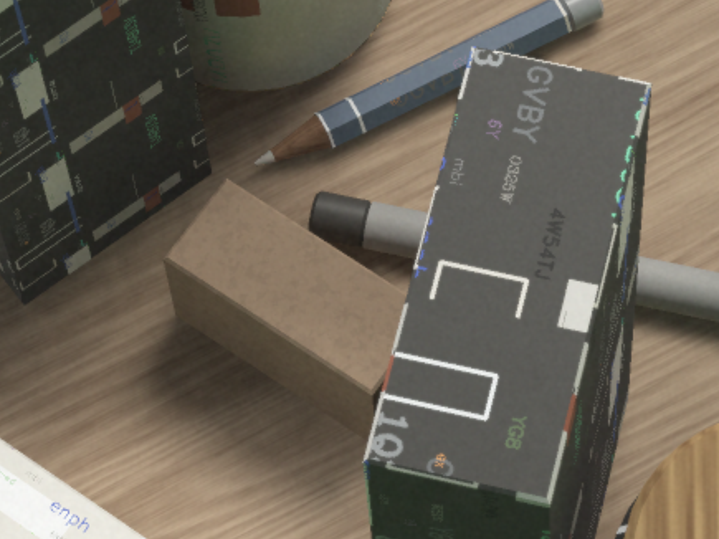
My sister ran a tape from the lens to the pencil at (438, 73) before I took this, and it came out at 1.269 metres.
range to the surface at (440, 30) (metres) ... 1.289
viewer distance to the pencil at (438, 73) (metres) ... 1.269
